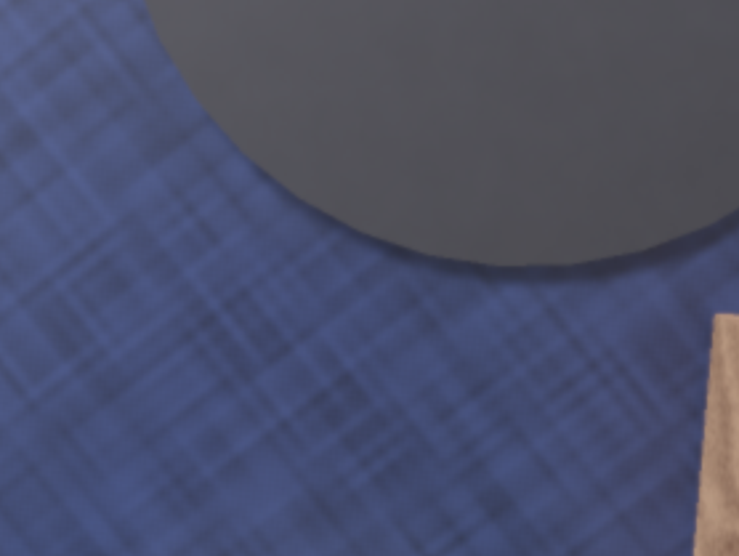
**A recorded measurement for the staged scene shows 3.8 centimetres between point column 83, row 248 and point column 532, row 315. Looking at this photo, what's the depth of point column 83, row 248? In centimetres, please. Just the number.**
11.1

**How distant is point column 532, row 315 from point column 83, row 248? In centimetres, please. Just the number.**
3.8

